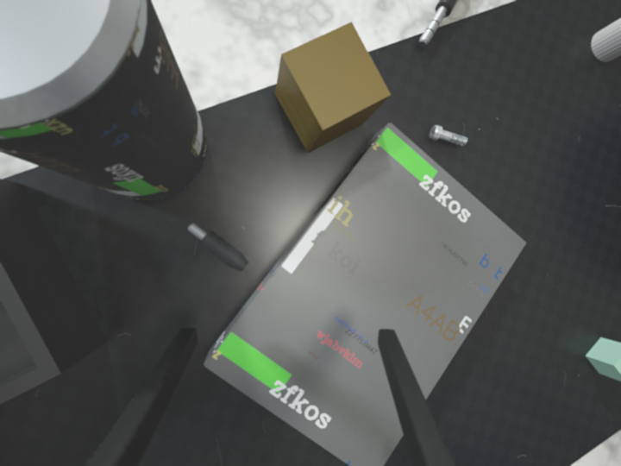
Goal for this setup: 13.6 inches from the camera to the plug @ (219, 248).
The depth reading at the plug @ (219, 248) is 7 inches.
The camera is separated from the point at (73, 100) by 2.7 inches.
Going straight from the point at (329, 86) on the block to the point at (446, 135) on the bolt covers 3.8 inches.
